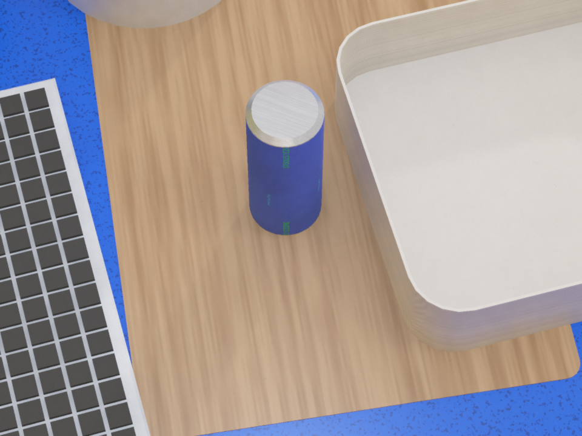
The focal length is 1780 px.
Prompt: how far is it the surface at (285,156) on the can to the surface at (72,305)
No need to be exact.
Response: 19 cm

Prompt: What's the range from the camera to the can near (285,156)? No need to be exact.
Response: 120 cm

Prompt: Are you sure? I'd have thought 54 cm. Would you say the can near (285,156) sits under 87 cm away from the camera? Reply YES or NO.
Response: NO

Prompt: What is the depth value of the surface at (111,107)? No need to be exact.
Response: 135 cm

